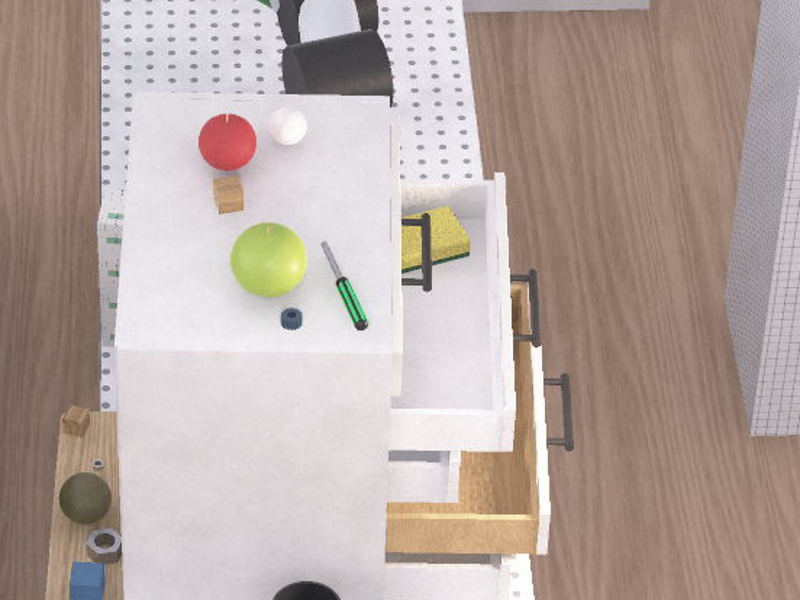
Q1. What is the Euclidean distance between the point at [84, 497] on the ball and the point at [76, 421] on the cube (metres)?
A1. 0.16 metres

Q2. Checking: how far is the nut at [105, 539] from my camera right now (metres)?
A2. 4.08 metres

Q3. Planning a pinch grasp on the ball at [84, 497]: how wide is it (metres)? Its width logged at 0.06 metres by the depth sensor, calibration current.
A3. 0.06 metres

